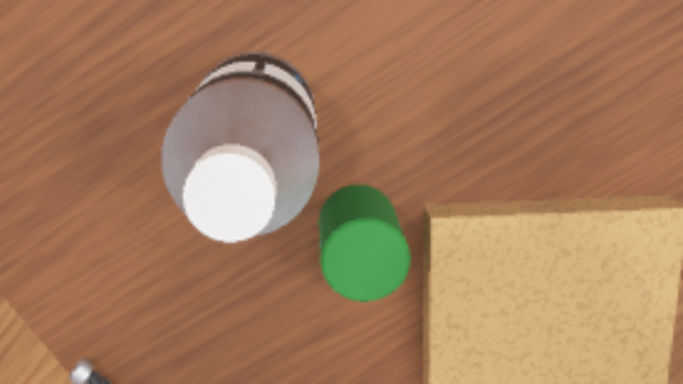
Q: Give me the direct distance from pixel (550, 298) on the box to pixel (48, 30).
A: Around 11.4 inches.
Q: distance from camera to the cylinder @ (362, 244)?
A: Around 14.1 inches.
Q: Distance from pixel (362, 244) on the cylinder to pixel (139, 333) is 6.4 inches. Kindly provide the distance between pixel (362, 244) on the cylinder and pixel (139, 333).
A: 6.4 inches.
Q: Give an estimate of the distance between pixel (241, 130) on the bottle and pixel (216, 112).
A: Around 0.6 inches.
